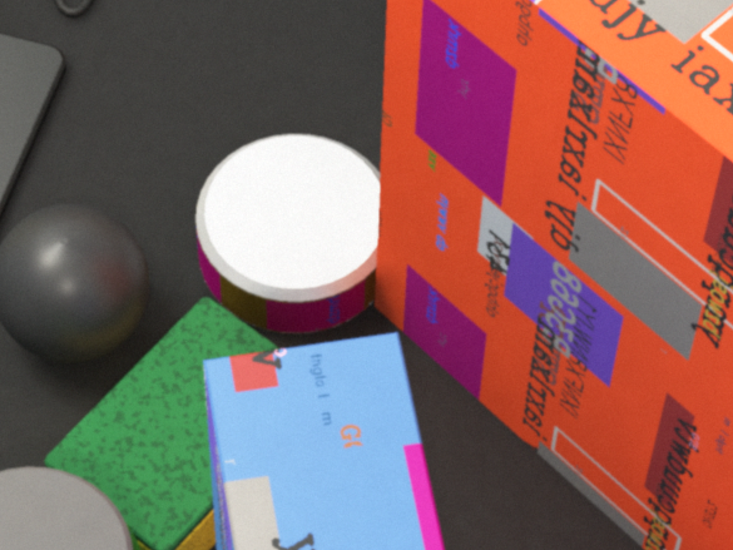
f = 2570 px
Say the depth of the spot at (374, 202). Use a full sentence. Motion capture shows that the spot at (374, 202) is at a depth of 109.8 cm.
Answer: Measured from the camera, the spot at (374, 202) is 109.8 cm away.
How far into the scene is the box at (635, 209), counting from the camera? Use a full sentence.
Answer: The box at (635, 209) has a depth from the camera of 88.4 cm.
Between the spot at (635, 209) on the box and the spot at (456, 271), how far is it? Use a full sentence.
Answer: The 3D distance between the spot at (635, 209) on the box and the spot at (456, 271) comes to 15.3 cm.
